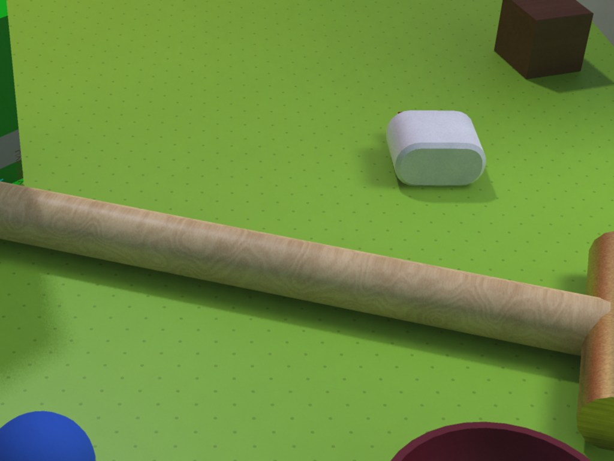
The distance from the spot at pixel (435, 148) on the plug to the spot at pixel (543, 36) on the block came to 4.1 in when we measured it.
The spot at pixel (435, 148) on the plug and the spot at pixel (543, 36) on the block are 4.1 in apart.
